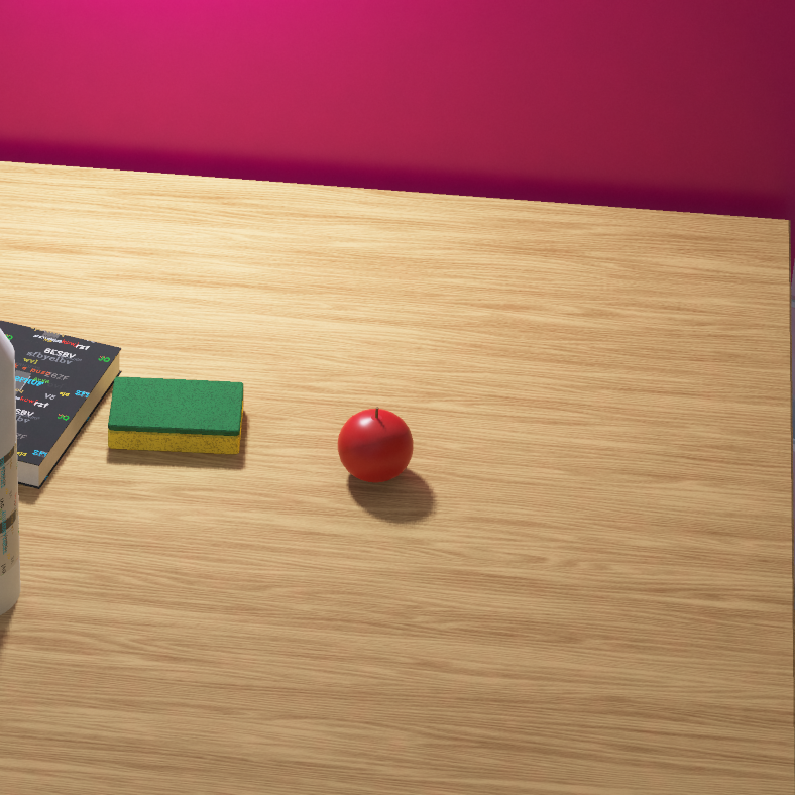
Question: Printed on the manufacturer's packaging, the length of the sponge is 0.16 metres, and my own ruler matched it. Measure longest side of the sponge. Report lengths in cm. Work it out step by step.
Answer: True span ≈ 16.0 cm (as stated)
No estimate is needed, so the answer is 16.0 cm.
